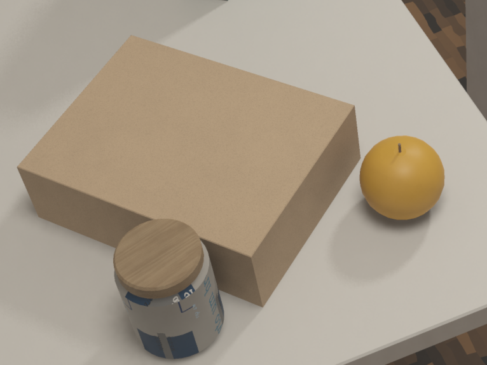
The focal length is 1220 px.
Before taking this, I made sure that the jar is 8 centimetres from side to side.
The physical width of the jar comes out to 8 centimetres.
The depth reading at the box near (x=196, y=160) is 113 centimetres.
